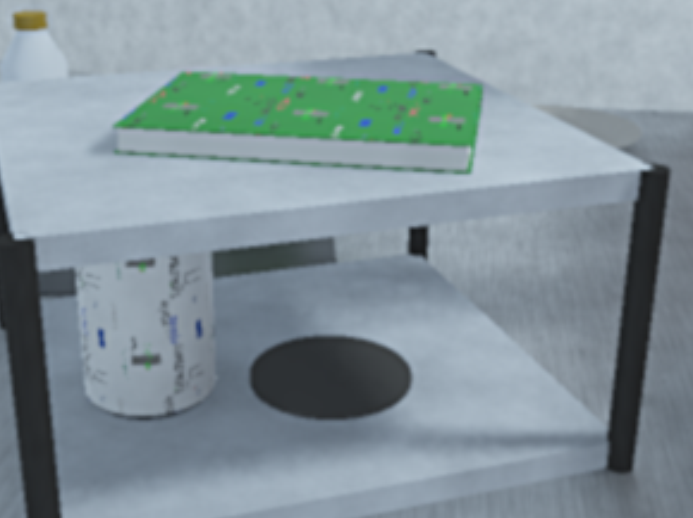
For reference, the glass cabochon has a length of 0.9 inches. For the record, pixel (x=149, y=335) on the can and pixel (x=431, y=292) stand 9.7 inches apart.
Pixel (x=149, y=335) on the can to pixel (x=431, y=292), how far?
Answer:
9.7 inches
